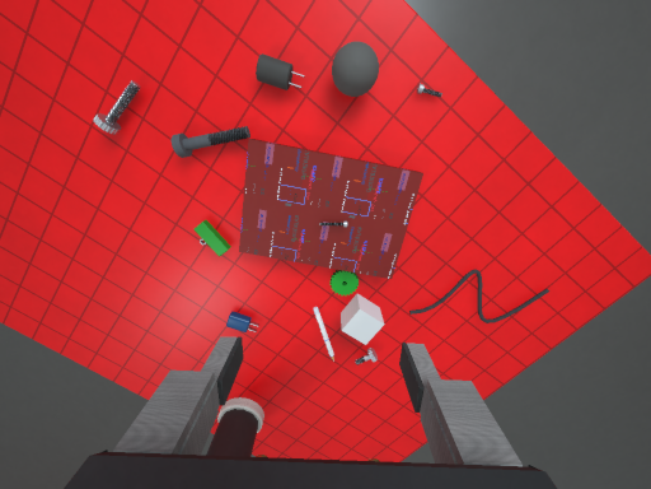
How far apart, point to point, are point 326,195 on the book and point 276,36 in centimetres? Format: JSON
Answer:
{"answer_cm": 20.7}
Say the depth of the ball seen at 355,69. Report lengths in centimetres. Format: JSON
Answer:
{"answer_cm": 31.6}
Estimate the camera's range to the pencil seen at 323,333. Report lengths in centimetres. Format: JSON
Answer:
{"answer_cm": 49.6}
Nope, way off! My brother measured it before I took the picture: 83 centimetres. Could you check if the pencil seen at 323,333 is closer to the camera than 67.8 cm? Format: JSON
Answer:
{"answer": false}
